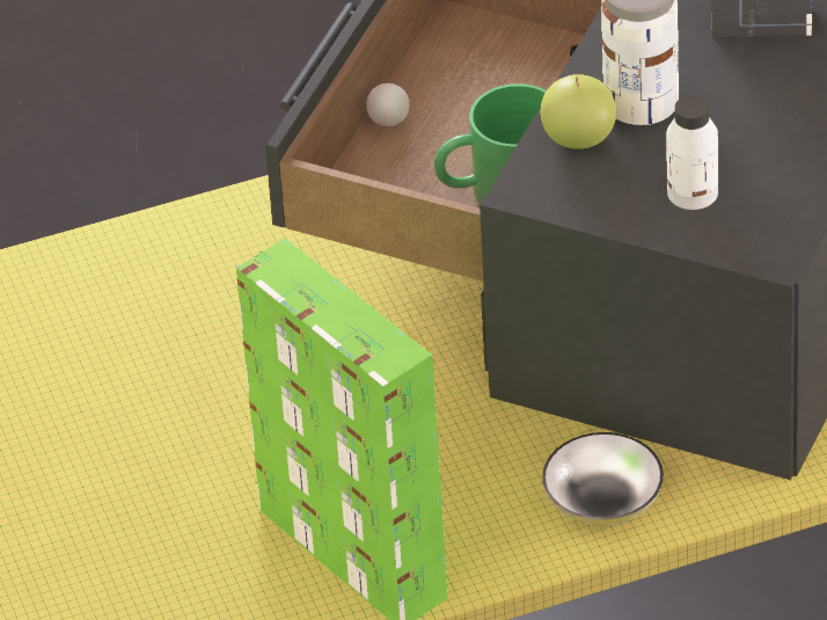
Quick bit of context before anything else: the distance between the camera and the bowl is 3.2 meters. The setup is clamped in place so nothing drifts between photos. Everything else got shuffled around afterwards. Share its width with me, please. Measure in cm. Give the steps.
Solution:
Distance ≈ 320.0 cm (your figure)
Endpoints: (542, 479), (661, 479)
Size in the image = 661 - 542 = 119 px
Focal length ≈ 5020 px
Real size = distance * size in the image / focal length = 320.0 * 119 / 5020 = 7.6 cm
